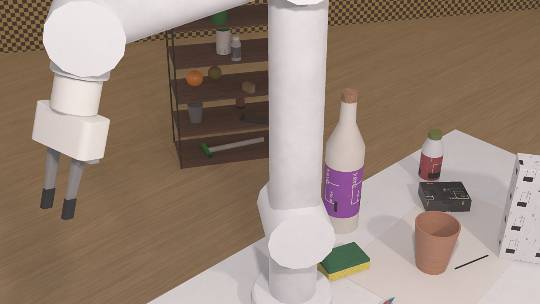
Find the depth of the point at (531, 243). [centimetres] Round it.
125 centimetres
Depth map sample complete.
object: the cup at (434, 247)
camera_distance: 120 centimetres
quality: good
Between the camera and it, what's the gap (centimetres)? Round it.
120 centimetres
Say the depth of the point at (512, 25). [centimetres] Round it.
496 centimetres
